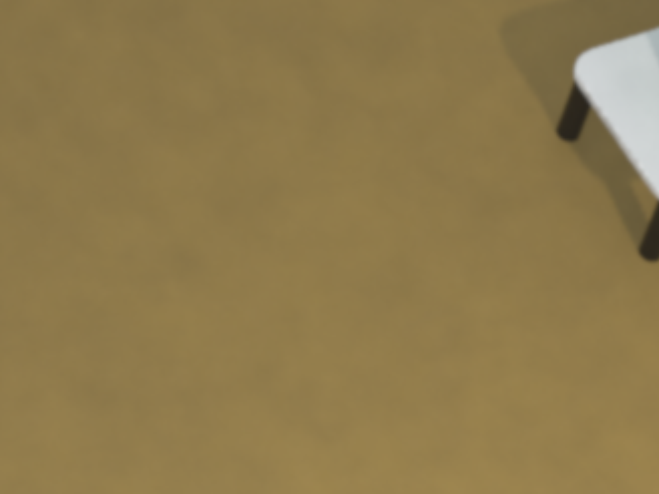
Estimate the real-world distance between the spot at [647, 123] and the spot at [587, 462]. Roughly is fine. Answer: 0.3 m
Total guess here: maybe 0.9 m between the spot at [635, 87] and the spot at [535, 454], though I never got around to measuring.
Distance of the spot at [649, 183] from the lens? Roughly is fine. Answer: 4.4 m
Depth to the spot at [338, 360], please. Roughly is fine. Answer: 4.4 m
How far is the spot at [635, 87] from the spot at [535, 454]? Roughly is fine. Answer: 0.3 m
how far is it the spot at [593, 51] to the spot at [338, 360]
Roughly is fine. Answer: 0.3 m
